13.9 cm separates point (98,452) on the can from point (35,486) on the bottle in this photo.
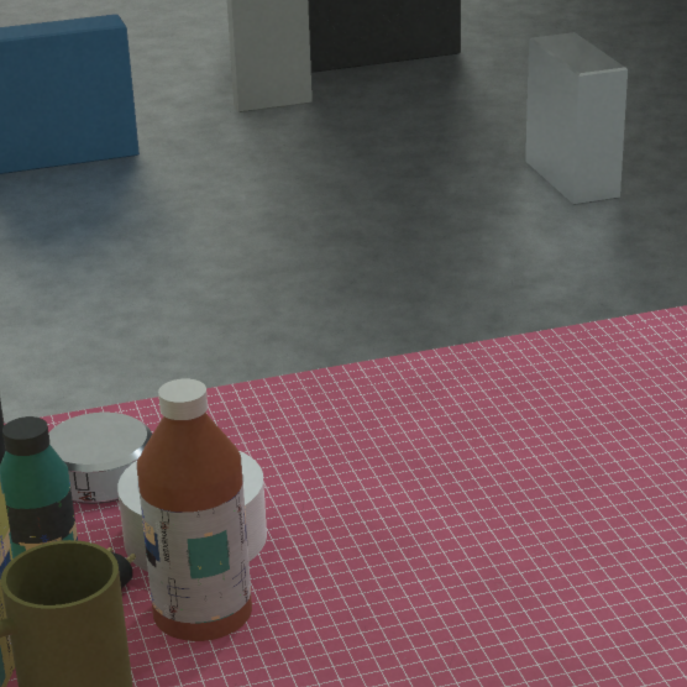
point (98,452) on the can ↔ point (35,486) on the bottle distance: 13.9 cm
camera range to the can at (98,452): 123.3 cm
